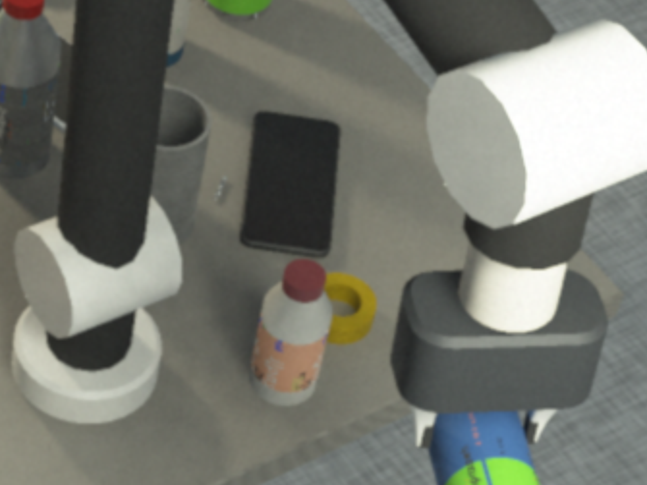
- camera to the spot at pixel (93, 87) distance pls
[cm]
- 157 cm
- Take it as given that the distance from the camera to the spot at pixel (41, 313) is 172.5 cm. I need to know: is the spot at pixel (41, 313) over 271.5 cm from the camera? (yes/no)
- no
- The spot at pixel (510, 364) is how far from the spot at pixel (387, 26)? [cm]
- 196.2 cm
